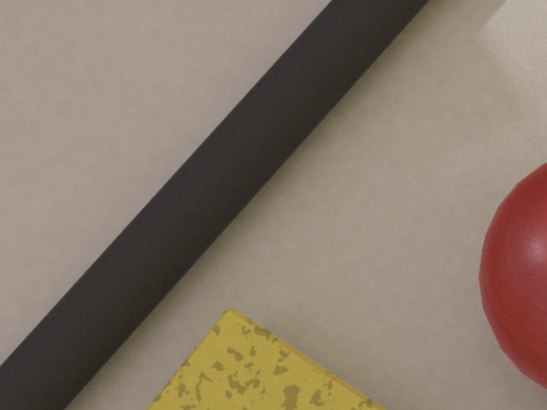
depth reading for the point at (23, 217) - 633 millimetres
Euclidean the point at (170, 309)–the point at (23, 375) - 56 millimetres
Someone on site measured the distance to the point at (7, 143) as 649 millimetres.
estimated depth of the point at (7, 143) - 649 millimetres
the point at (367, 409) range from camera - 541 millimetres
